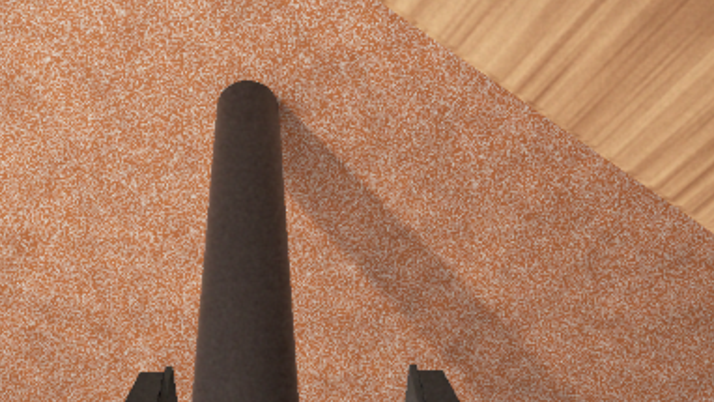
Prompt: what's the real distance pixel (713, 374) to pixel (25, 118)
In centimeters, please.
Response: roughly 138.9 cm

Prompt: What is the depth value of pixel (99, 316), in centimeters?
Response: roughly 118.5 cm

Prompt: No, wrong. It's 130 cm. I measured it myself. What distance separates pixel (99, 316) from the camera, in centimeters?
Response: 130 cm

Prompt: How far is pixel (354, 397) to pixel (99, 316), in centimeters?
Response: roughly 58.6 cm

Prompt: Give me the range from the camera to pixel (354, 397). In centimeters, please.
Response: roughly 152.5 cm

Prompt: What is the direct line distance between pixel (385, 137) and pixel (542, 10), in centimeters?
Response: roughly 91.6 cm

